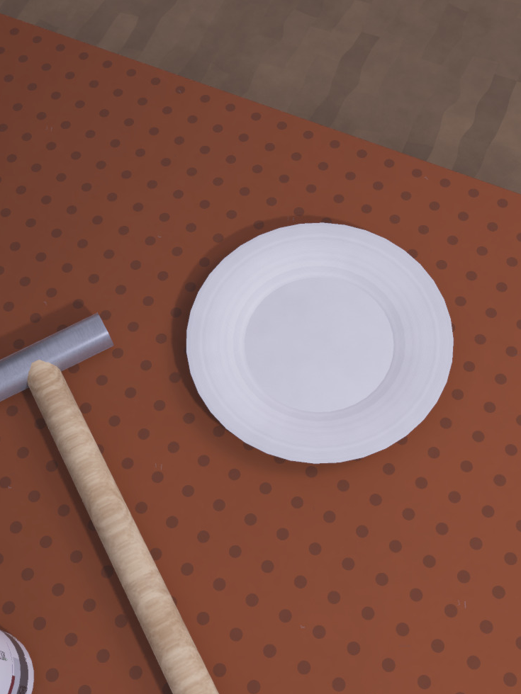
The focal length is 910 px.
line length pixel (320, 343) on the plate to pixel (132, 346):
139 millimetres
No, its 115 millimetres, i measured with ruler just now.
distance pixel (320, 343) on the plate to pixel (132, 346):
115 millimetres
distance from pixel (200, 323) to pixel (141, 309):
44 millimetres
